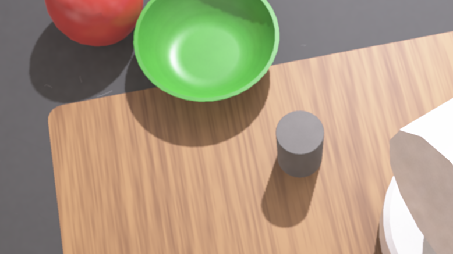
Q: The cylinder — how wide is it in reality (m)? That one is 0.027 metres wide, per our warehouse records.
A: 0.027
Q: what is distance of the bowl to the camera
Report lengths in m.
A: 0.48
